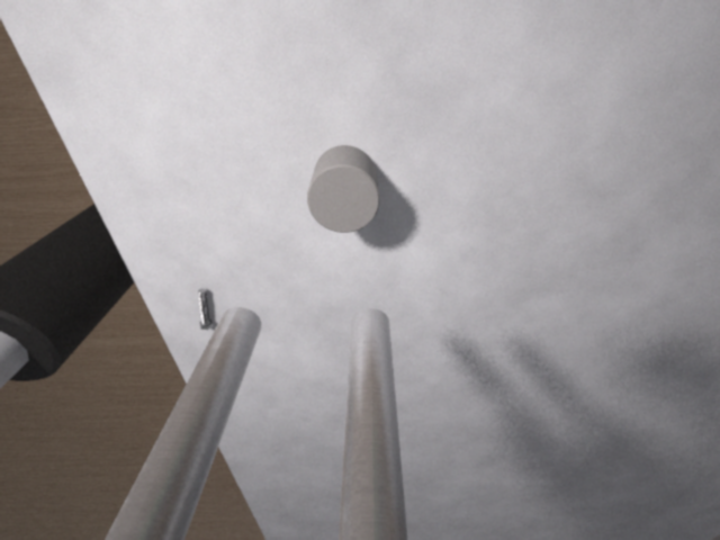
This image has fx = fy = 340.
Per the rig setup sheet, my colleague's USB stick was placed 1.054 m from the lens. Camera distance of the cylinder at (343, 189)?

0.181 m.

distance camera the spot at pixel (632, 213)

0.232 m.

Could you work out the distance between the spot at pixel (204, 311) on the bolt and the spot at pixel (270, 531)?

0.474 m.

